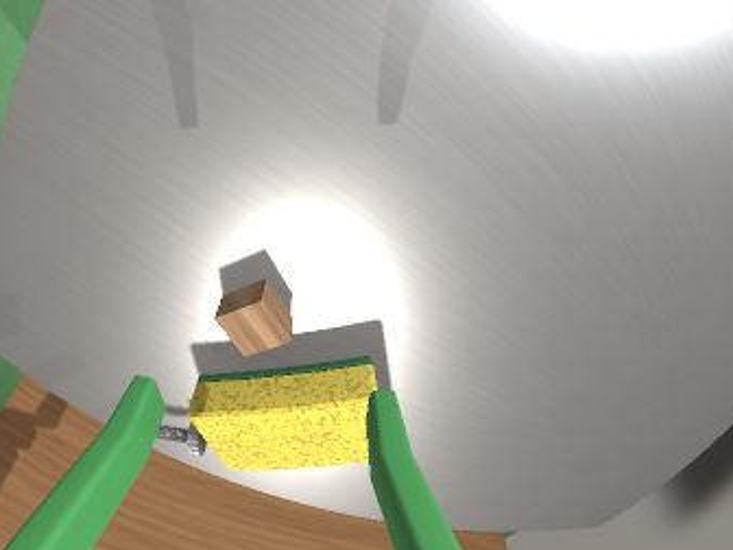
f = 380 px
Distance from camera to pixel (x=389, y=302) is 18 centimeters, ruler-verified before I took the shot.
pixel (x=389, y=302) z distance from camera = 18 centimeters
